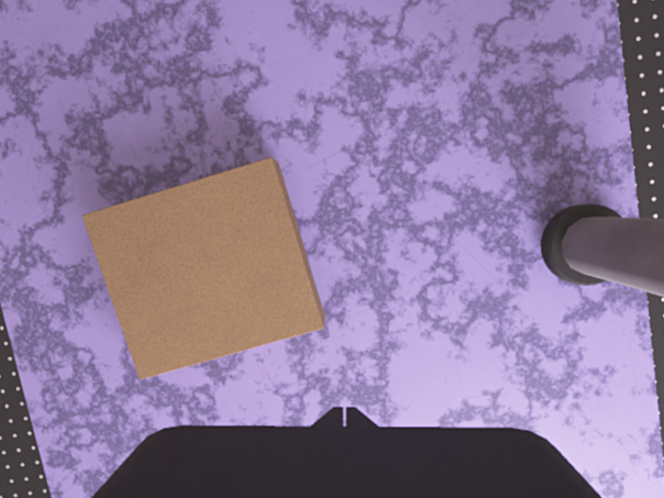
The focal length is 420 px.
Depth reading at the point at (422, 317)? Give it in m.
0.491 m.
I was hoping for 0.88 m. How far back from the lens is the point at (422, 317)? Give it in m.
0.491 m.
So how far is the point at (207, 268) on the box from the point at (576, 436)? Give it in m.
0.473 m.
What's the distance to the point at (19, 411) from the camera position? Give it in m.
1.522 m.
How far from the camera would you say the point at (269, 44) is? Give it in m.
0.467 m.
